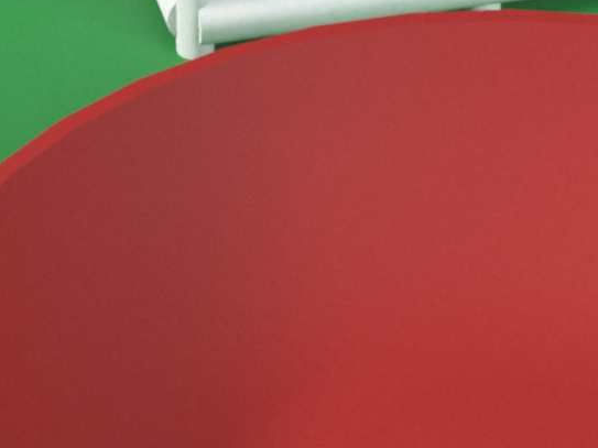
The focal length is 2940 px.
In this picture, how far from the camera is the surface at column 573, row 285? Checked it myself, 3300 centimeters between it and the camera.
I think there's been a mix-up: it looks like 42.7 centimeters, not 3300 centimeters.

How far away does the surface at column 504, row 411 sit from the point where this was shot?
About 41.1 centimeters.

